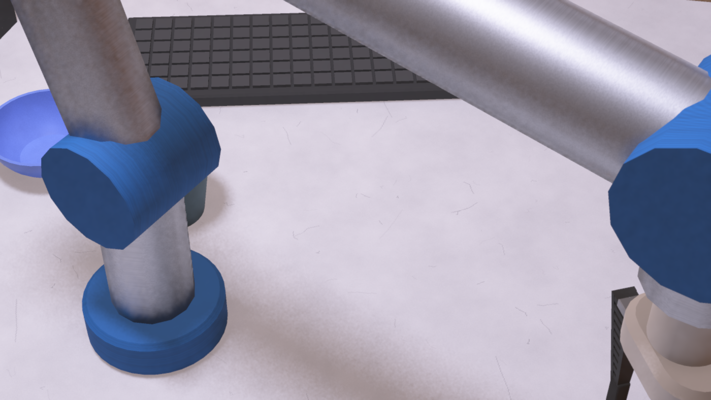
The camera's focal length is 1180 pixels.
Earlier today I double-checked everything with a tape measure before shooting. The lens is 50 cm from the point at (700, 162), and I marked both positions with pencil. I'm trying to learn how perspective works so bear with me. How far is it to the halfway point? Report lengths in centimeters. That comes to 25 centimetres.
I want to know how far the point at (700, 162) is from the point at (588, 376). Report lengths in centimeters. Straight line: 46.5 centimetres.
